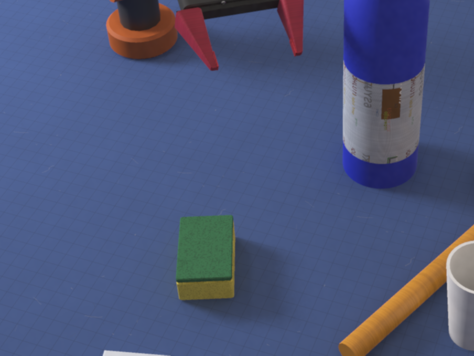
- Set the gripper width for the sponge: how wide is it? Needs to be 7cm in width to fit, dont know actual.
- 5.9cm.
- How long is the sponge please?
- 9.2cm.
